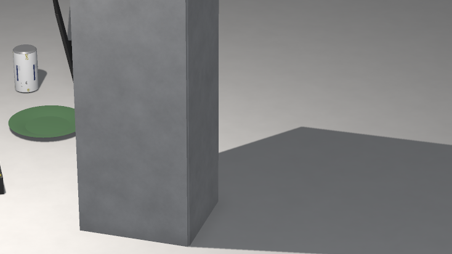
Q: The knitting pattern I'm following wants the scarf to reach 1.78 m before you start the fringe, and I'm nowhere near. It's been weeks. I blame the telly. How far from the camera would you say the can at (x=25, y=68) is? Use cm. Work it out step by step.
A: Real size ≈ 6.4 cm
Opposite edges: (13, 69), (37, 68)
Size in pixels = sqrt((37 - 13)^2 + (69 - 68)^2) = 24 px
Focal length ≈ 1410 px
Depth = focal length * real size / size in pixels = 1410 * 6.4 / 24 = 376.0 cm
